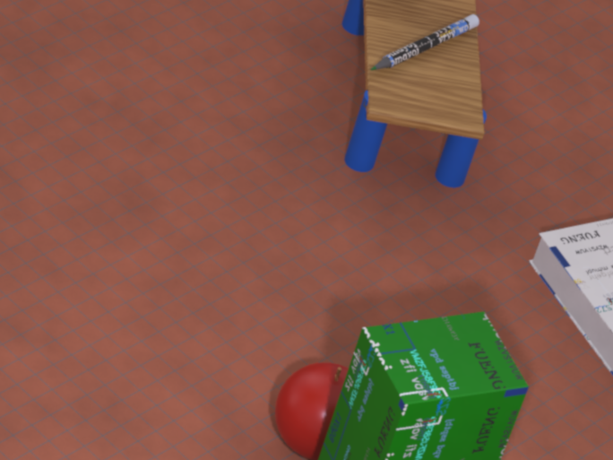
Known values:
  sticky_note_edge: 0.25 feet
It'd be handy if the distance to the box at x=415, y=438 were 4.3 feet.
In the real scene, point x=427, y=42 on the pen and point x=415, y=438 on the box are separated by 1.5 feet, point to point.
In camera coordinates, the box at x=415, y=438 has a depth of 6.3 feet.
